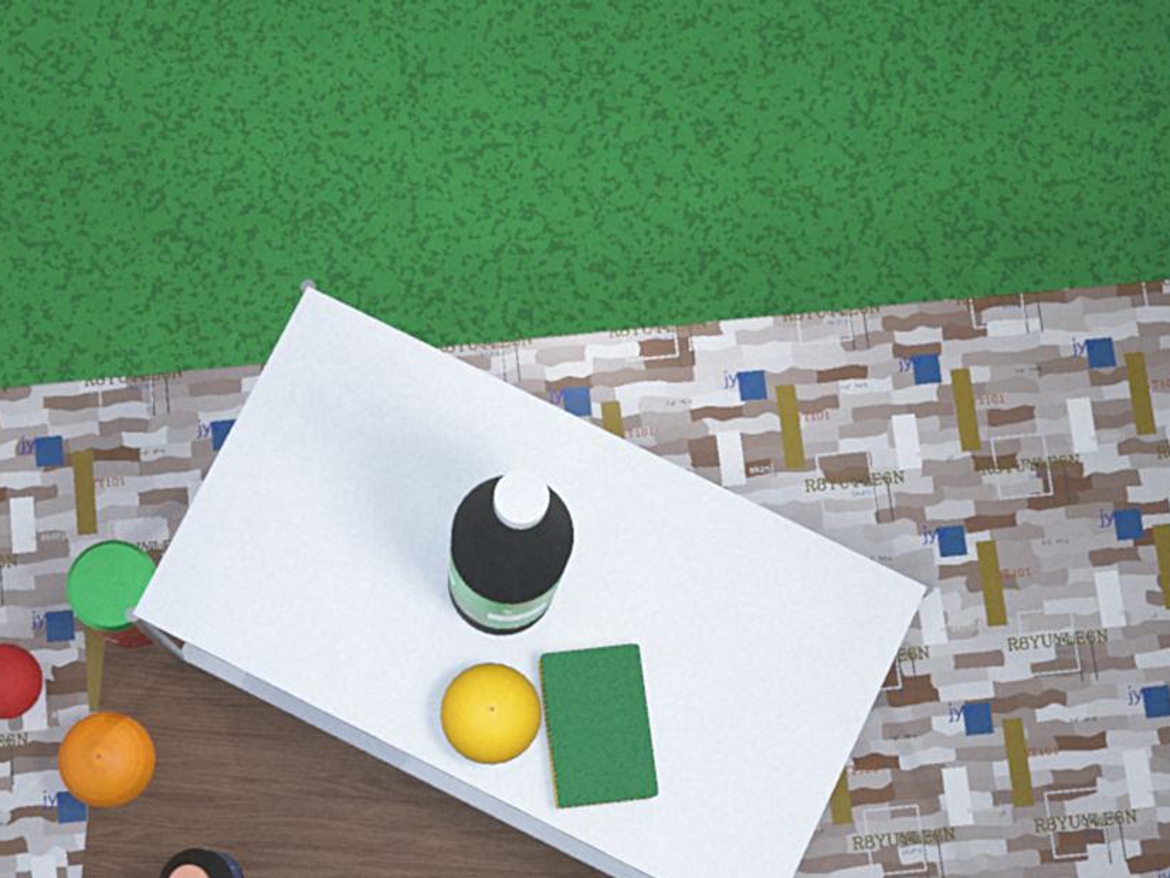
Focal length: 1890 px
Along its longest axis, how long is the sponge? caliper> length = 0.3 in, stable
That 0.3 in doesn't fit this picture. I'd estimate 0.3 feet.
